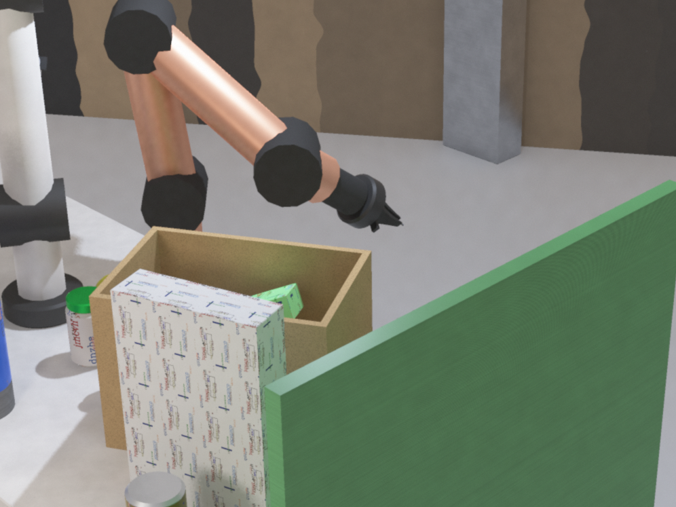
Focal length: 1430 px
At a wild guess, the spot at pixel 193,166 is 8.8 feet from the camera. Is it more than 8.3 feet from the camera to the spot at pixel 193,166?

No

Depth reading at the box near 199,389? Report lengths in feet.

Around 5.2 feet

